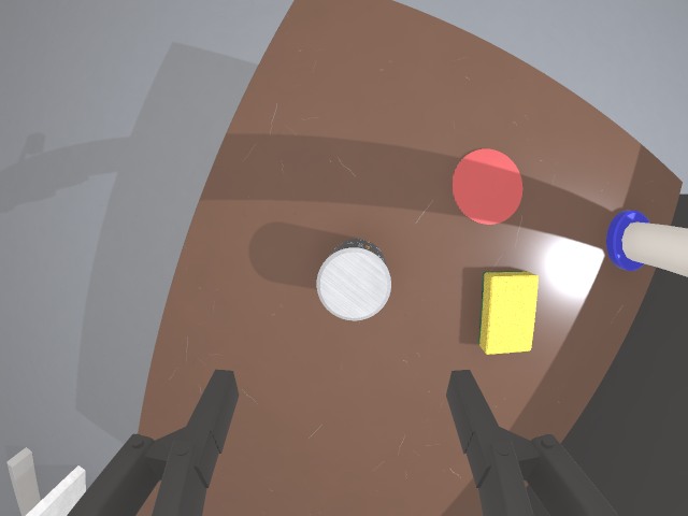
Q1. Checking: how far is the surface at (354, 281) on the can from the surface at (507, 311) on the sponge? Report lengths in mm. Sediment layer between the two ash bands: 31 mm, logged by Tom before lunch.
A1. About 212 mm

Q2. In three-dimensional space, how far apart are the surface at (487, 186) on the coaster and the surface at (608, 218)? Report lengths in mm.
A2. About 208 mm

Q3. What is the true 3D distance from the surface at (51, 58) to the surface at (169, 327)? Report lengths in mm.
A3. About 1690 mm

